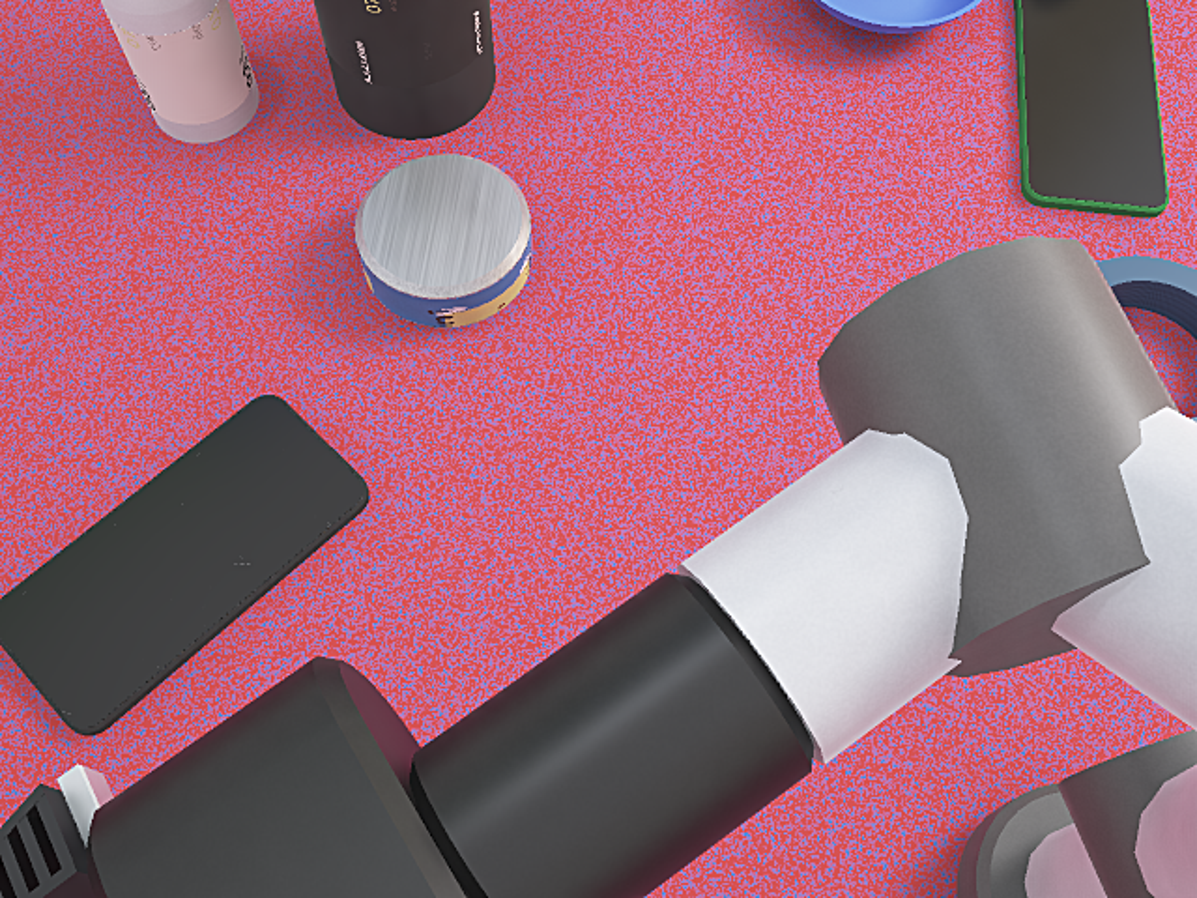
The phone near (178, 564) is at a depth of 54.8 cm.
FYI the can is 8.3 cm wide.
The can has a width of 8.3 cm.
